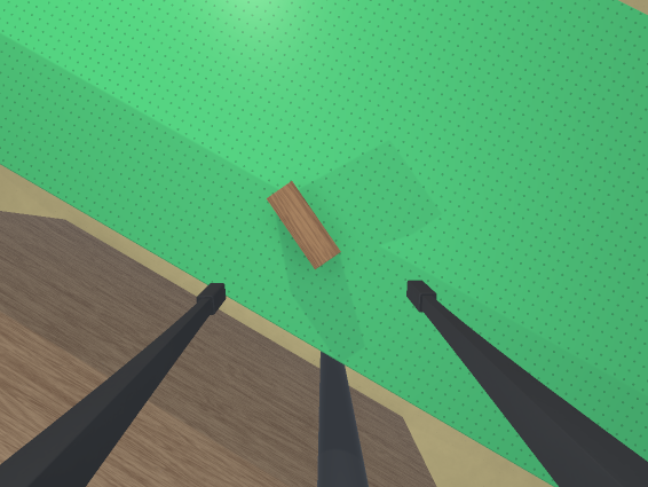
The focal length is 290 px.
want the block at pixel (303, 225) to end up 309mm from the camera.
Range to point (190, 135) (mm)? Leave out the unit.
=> 452
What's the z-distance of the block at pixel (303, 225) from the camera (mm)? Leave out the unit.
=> 386
